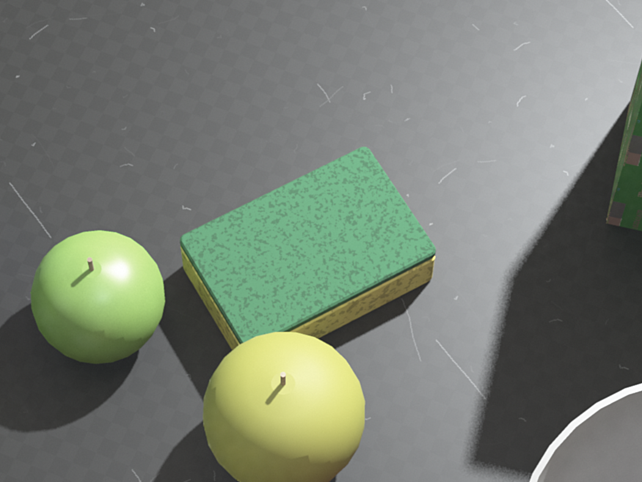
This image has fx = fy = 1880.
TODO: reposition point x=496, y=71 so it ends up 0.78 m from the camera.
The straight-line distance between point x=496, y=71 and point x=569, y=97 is 0.042 m.
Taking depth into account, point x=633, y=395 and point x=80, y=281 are 0.265 m apart.
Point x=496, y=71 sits 1.026 m from the camera.
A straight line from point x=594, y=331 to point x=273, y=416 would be 0.19 m long.
